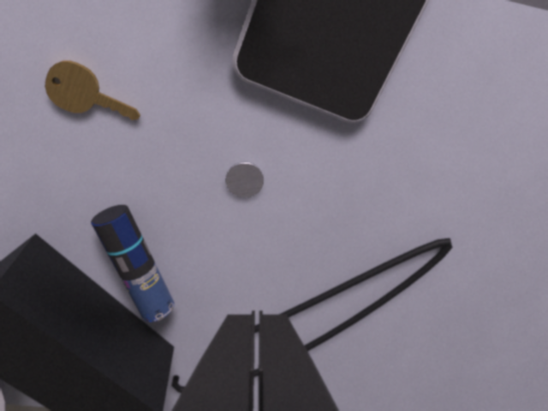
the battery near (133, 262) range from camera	245 mm
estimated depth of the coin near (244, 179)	246 mm
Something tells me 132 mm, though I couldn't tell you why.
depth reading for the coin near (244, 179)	246 mm
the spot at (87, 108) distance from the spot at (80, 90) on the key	9 mm
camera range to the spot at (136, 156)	237 mm
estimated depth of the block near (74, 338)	235 mm
